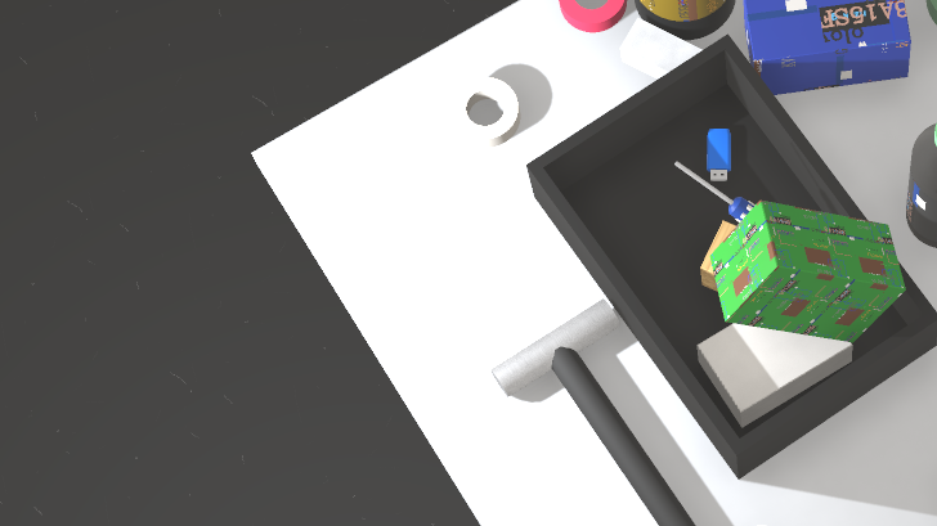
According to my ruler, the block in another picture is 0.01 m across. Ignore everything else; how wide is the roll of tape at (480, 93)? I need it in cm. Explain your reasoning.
Depth ≈ 242.8 cm
Edges: (454, 122), (518, 101)
Size in the image = √((518 − 454)² + (122 − 101)²) = 67 px
Focal length ≈ 2900 px
Real size = depth × size in the image ÷ focal length = 242.8 × 67 ÷ 2900 = 5.6 cm
